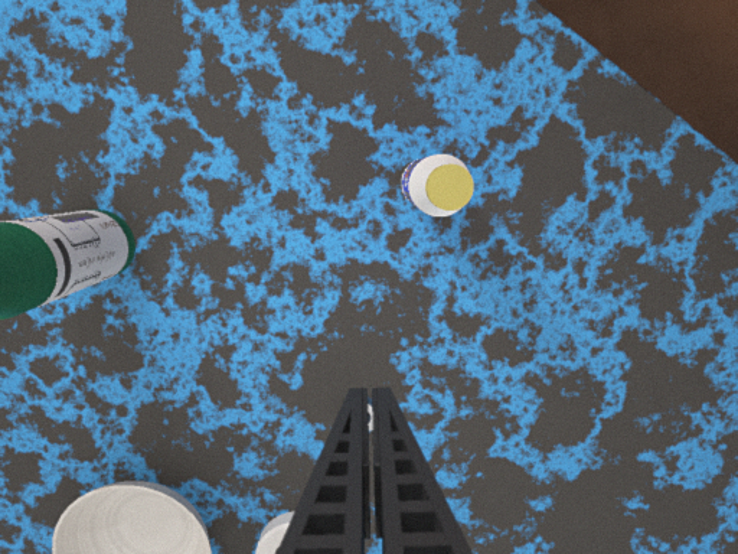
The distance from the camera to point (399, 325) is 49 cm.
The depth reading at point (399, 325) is 49 cm.
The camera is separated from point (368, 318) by 49 cm.
